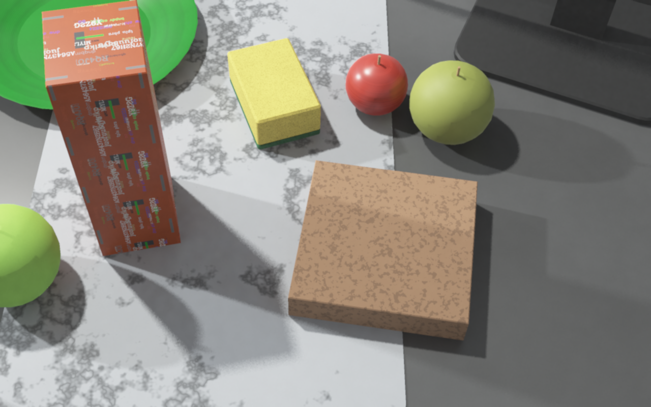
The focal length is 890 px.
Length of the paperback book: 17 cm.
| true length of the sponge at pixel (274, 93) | 10.3 cm |
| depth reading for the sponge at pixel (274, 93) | 82.7 cm |
